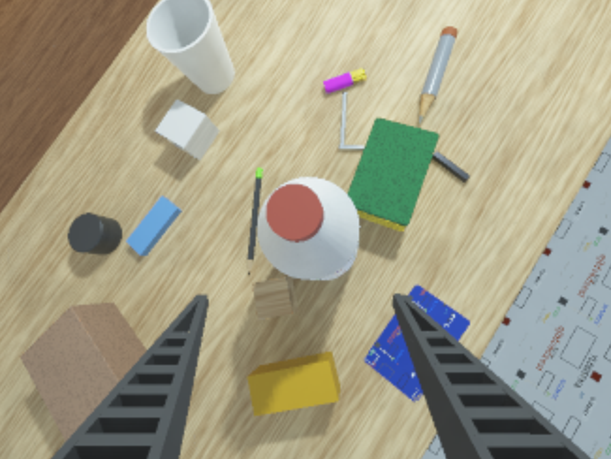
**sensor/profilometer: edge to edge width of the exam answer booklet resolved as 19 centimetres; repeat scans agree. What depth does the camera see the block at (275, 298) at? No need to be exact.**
roughly 33 centimetres

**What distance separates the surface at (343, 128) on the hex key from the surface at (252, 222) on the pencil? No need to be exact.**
roughly 14 centimetres

